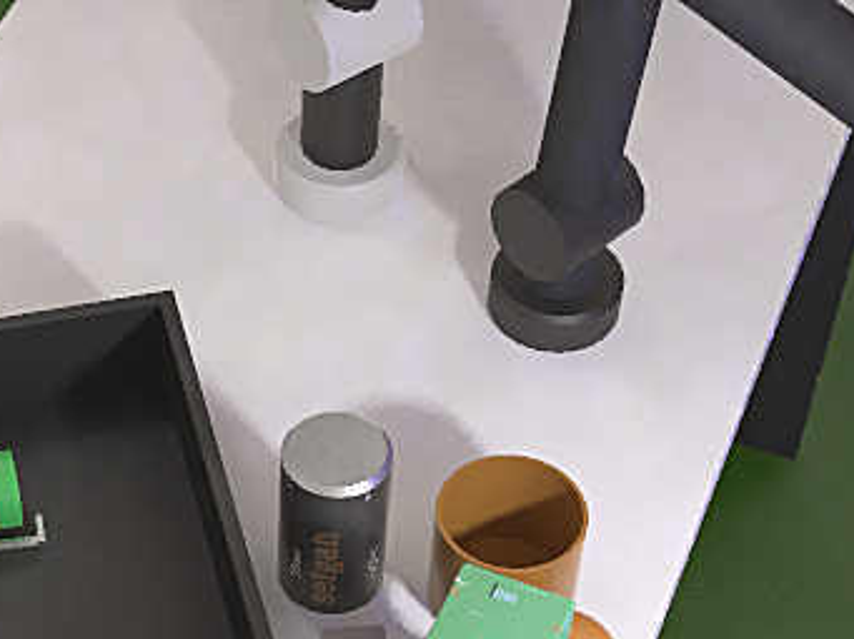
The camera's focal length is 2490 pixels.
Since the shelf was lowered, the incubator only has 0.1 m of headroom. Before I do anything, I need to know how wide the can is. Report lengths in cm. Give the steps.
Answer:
Distance ≈ 146.7 cm
Endpoints: (278, 509), (386, 515)
Apparent size = sqrt((386 - 278)^2 + (515 - 509)^2) = 108 px
Actual size = distance * apparent size / focal length = 146.7 * 108 / 2490 = 6.4 cm
